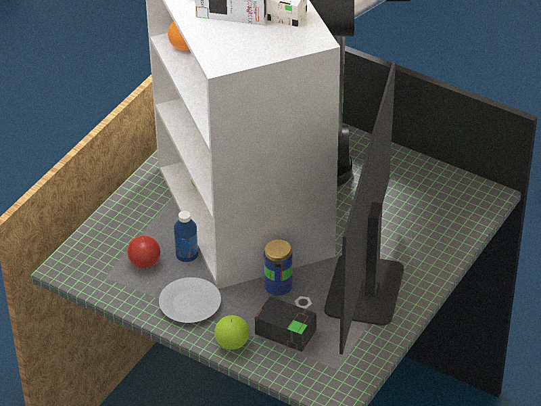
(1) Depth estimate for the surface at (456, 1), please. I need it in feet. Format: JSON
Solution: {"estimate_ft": 21}
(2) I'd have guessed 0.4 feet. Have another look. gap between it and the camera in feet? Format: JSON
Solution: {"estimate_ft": 21}
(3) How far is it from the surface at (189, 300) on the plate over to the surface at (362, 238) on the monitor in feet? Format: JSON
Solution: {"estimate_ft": 1.6}
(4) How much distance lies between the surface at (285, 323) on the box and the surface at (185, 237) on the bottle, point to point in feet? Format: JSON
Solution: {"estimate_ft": 1.2}
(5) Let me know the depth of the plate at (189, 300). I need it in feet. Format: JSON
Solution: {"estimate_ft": 13.5}
